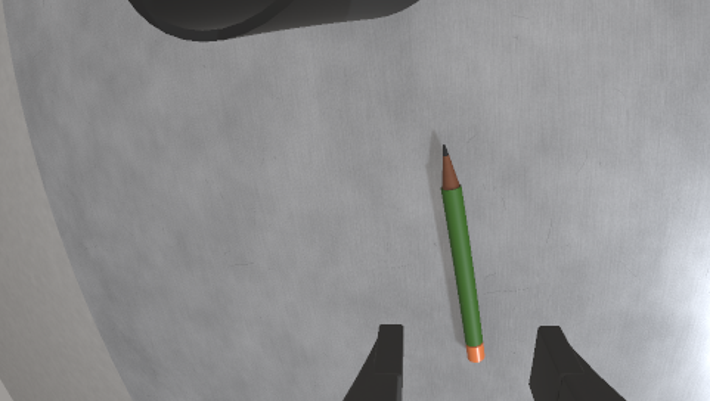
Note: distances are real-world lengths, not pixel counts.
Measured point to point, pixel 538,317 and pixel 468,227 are 5.7 cm apart.
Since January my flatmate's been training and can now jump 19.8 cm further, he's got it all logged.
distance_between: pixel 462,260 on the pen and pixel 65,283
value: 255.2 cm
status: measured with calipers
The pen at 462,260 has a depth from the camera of 21.5 cm.
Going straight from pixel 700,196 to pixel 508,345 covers 12 cm.
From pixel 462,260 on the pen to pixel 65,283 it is 255.2 cm.
